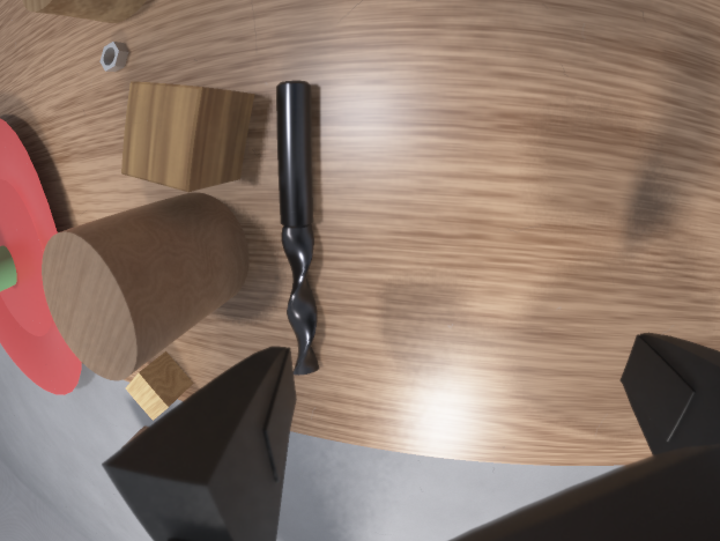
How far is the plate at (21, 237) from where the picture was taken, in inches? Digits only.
7.7
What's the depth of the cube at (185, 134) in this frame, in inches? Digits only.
4.1
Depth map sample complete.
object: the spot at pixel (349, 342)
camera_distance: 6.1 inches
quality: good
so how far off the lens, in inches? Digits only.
6.1
